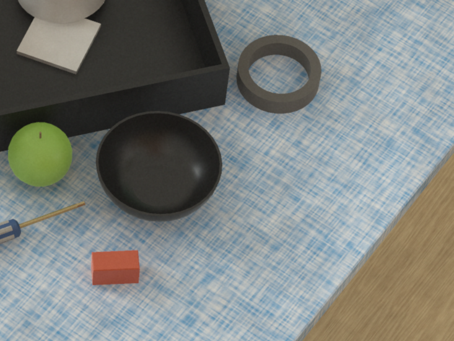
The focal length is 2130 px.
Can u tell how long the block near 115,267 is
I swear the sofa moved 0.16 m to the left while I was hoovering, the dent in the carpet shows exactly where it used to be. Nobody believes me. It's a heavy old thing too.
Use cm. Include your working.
Distance ~ 241.2 cm
Edge pixels: (91, 268), (138, 266)
Apparent size = sqrt((138 - 91)**2 + (268 - 266)**2) = 47 px
Physical size = distance * apparent size / focal length = 241.2 * 47 / 2130 = 5.3 cm
